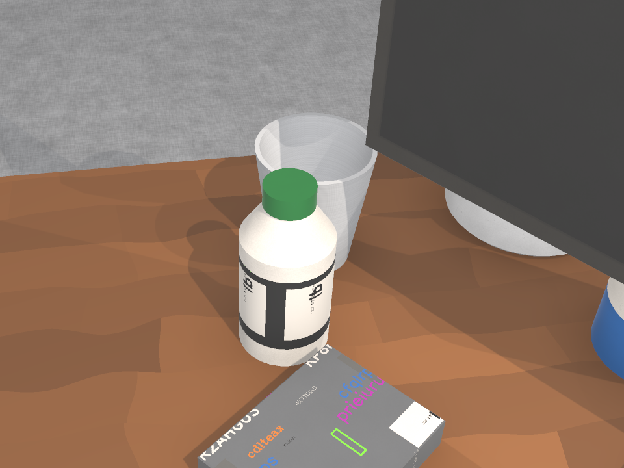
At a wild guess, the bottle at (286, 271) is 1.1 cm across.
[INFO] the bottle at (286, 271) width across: 5.4 cm
